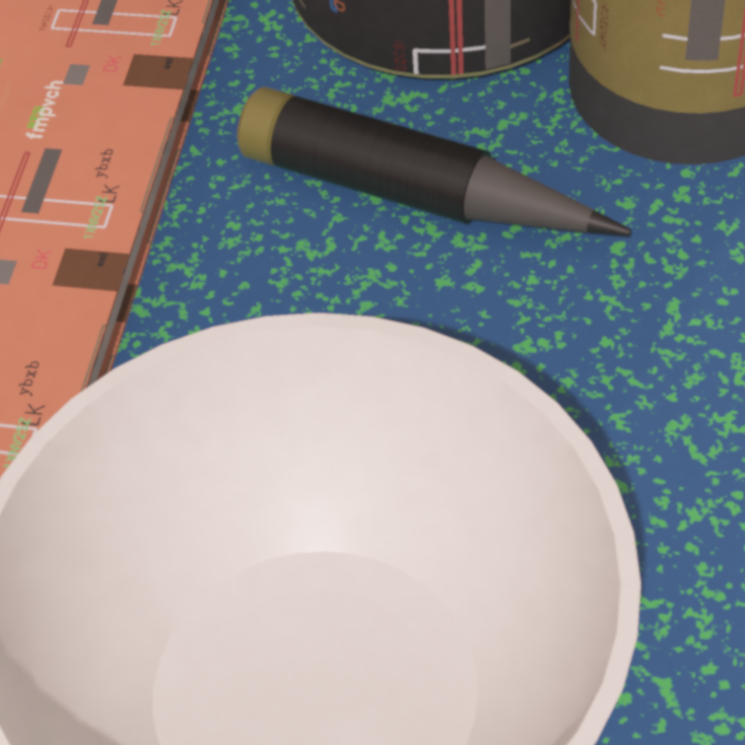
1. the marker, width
1.5 centimetres
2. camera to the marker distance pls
37.2 centimetres
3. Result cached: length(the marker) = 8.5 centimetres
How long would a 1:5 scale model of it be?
1.7 centimetres
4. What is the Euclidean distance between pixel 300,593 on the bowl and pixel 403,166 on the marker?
9.7 centimetres
